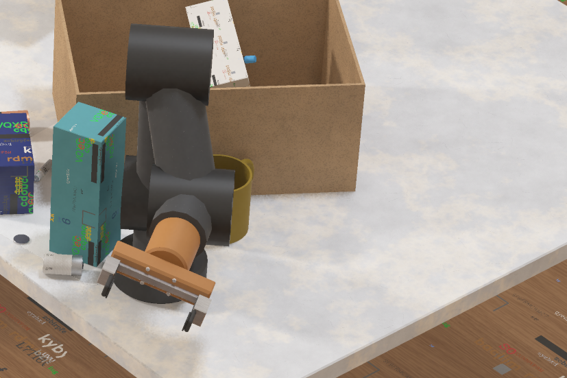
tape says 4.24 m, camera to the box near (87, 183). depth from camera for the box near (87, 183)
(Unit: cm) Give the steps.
Depth = 424.0 cm, as given
So the depth is 424.0 cm.
